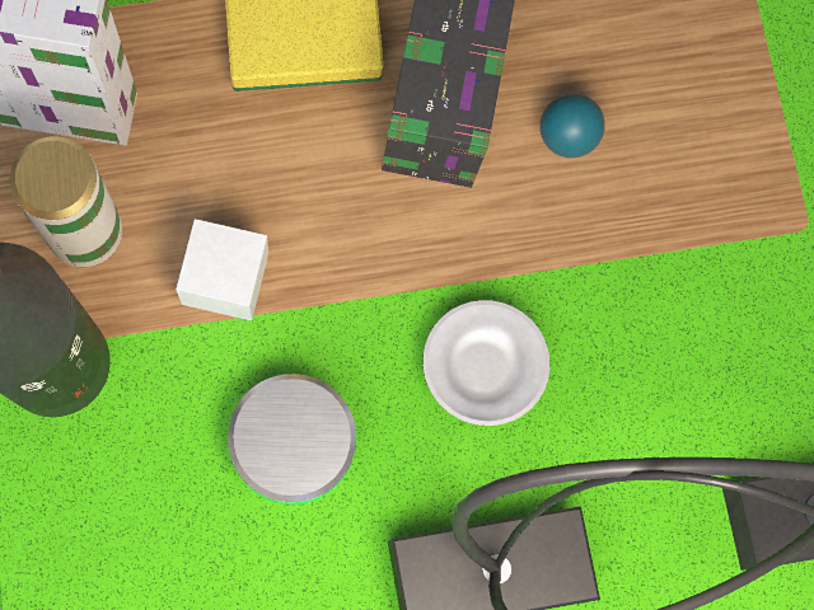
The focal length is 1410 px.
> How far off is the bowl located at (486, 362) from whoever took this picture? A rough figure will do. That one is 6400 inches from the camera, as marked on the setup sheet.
That 6400 inches doesn't fit this picture. I'd estimate 38 inches.
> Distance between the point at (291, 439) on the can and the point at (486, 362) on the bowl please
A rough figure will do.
About 6 inches
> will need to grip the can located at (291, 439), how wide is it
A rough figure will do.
About 3 inches
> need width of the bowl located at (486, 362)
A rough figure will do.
About 3 inches
